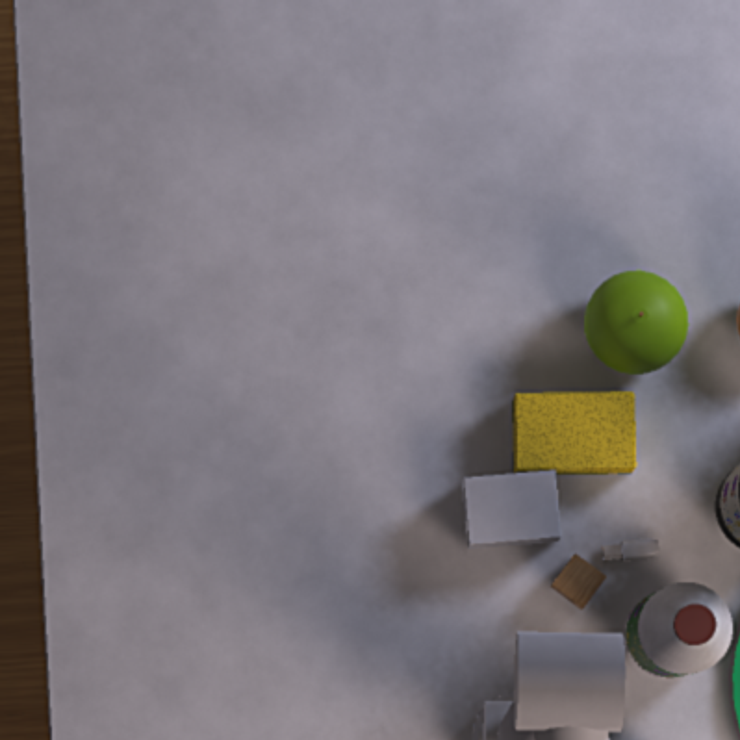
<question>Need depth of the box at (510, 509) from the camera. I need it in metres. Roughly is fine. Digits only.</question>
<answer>2.2</answer>
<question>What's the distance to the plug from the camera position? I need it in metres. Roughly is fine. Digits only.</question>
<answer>2.3</answer>
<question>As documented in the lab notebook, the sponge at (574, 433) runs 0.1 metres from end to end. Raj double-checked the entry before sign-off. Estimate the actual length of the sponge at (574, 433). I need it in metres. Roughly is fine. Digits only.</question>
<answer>0.1</answer>
